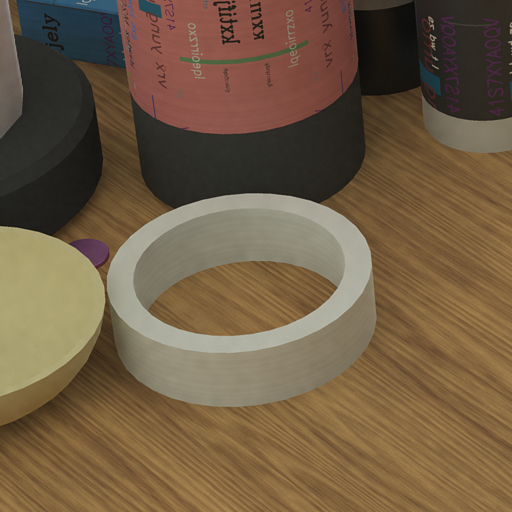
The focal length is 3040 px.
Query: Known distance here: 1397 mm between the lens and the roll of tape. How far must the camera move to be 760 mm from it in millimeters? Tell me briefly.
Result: Going by the figure you gave, it's 637 mm.
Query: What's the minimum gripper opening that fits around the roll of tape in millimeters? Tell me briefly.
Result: 124 mm wide.
